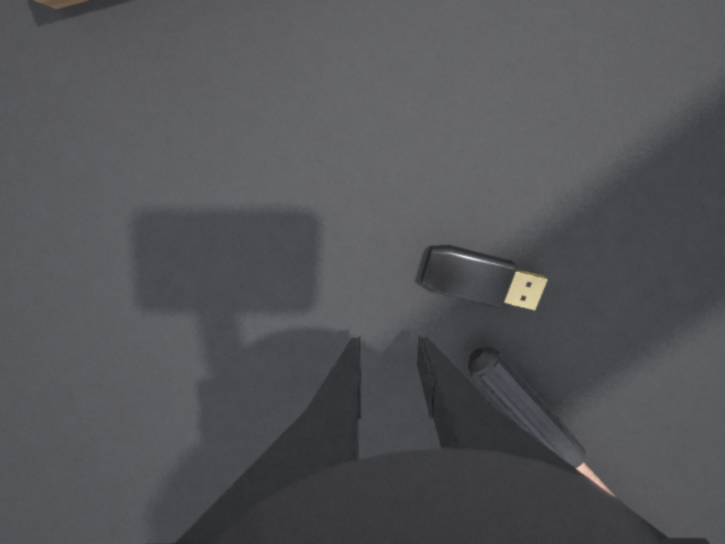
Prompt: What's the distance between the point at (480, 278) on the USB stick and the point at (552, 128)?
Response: 5.3 centimeters

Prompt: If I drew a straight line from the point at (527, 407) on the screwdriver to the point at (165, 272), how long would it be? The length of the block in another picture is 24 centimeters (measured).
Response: 14.3 centimeters

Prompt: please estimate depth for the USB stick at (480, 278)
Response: 14.7 centimeters

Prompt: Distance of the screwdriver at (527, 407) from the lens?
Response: 15.7 centimeters

